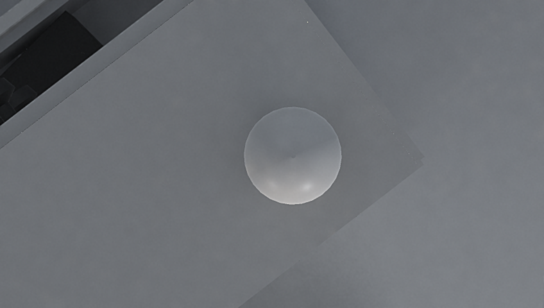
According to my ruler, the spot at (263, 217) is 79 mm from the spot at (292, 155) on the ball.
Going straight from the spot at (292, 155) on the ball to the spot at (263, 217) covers 79 mm.
